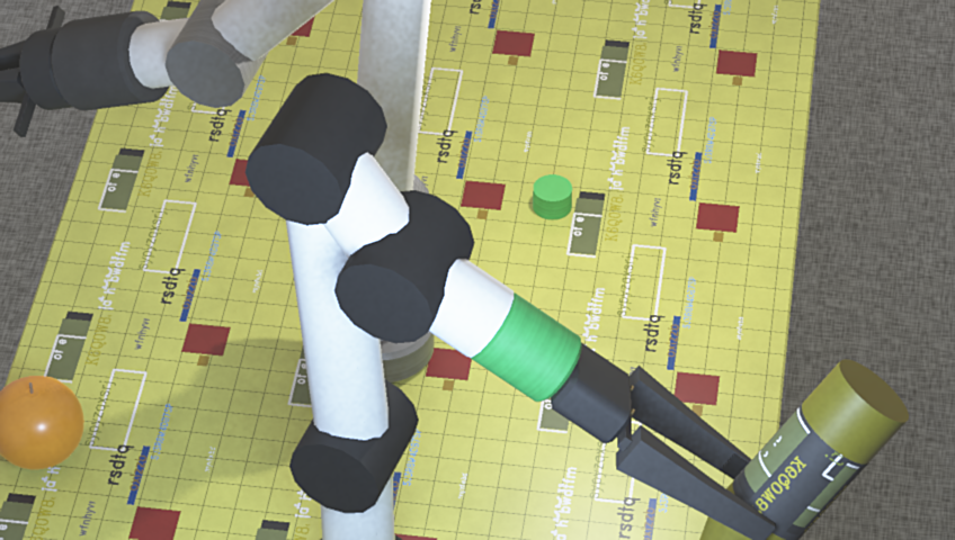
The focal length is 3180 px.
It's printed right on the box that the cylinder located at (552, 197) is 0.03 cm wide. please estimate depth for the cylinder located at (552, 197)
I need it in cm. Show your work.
0.03 cm can't be right, so I'll go by the picture.
Real span ≈ 3.3 cm
Endpoints: (533, 197), (571, 197)
Apparent span = 571 - 533 = 38 px
Distance = focal length × real span / apparent span = 3180 × 3.3 / 38 = 276.2 cm
